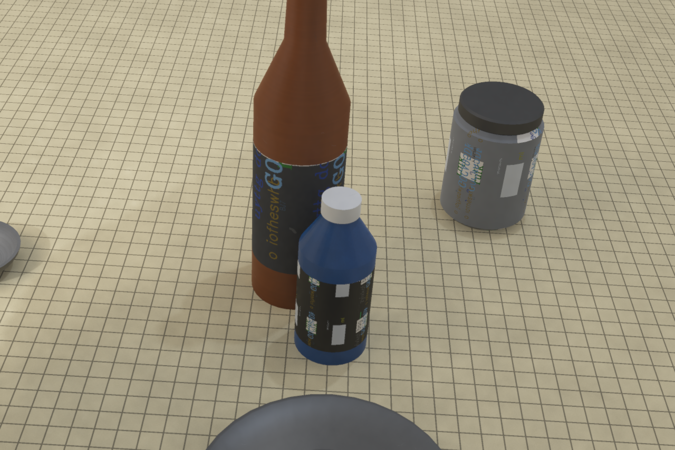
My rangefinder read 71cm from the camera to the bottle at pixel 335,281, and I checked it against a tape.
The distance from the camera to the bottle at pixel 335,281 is 71cm.
